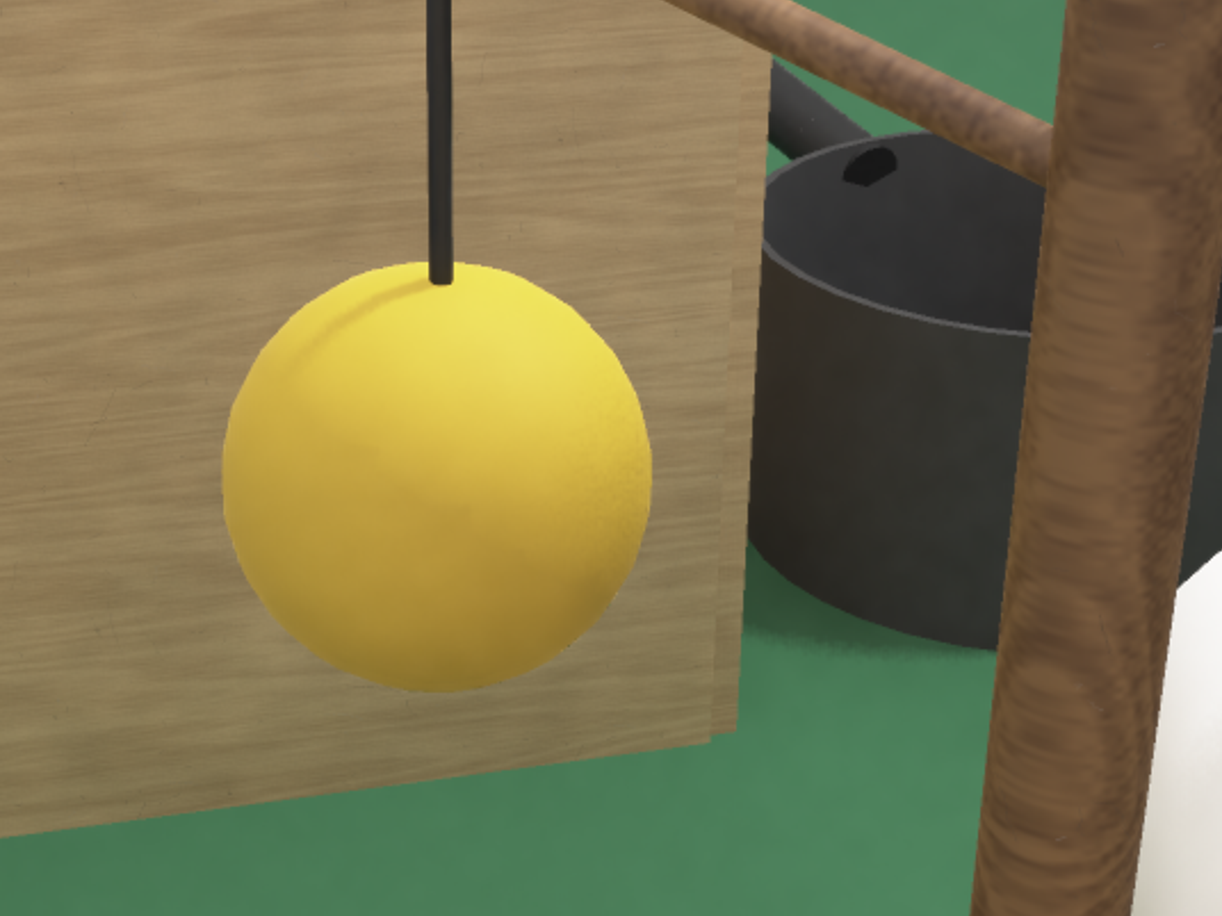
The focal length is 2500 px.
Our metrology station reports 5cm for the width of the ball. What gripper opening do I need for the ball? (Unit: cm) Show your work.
True size = 5.0 cm (your figure)
No estimate is needed, so the answer is 5.0 cm.
